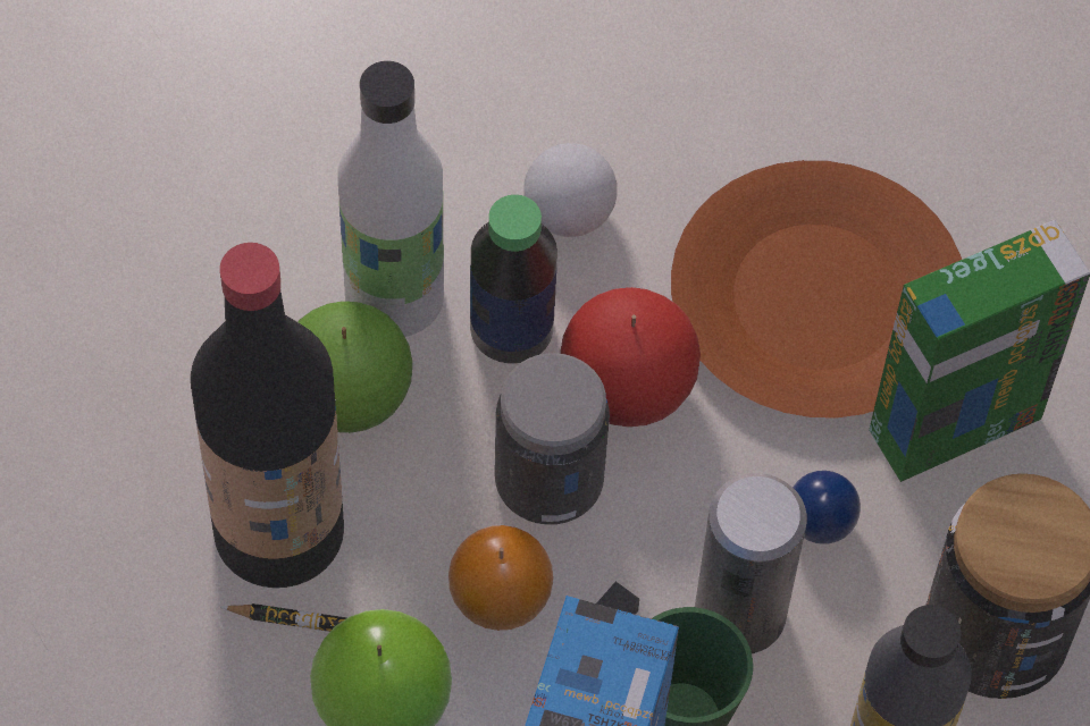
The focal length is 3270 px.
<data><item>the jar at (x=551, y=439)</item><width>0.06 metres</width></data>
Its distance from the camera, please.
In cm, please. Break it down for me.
Actual span ≈ 6.0 cm (given)
Endpoints: (495, 435), (606, 442)
Span in pixels = √((606 − 495)² + (442 − 435)²) = 111 px
Depth = focal length × actual span ÷ span in pixels = 3270 × 6.0 ÷ 111 = 176.8 cm
